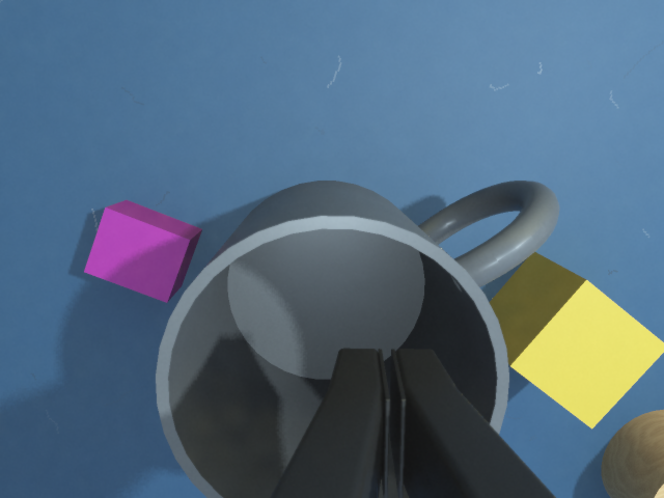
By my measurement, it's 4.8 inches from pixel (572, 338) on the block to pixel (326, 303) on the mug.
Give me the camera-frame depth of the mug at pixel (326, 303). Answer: The depth is 11.9 inches.
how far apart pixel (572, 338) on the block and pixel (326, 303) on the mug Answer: It comes to 4.8 inches.
